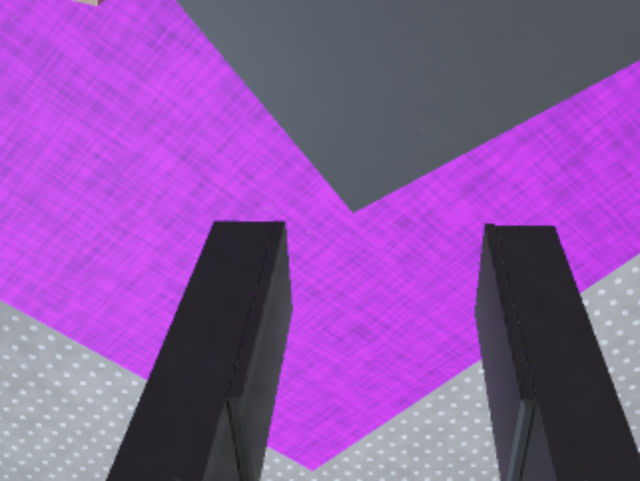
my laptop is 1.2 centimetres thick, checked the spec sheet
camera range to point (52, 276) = 53.5 centimetres.
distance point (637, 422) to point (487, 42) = 151.1 centimetres.
